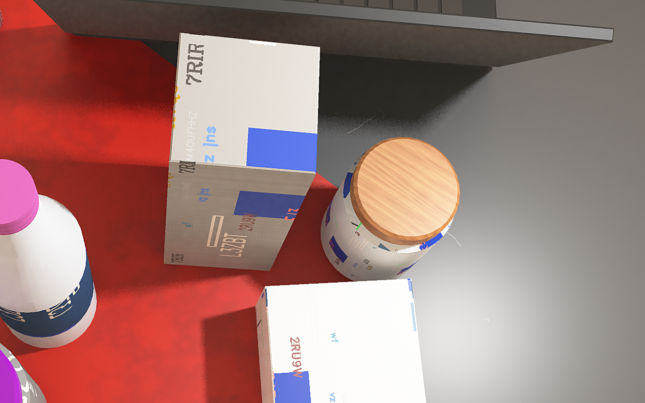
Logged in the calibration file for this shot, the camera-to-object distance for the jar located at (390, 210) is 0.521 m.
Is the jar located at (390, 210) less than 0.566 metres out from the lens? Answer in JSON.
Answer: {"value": true}
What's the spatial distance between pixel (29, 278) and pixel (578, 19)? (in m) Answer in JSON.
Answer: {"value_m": 0.437}
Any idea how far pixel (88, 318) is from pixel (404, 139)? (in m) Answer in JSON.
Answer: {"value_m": 0.205}
